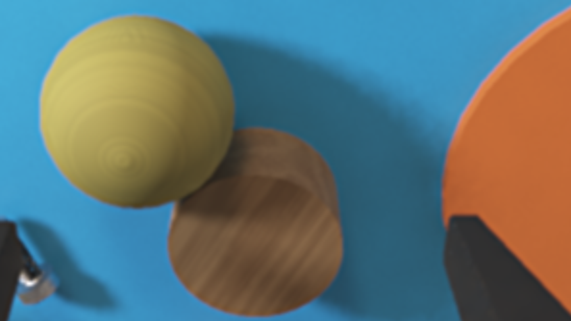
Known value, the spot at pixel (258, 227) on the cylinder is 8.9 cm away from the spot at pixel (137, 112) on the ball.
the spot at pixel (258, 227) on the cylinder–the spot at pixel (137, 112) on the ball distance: 8.9 cm
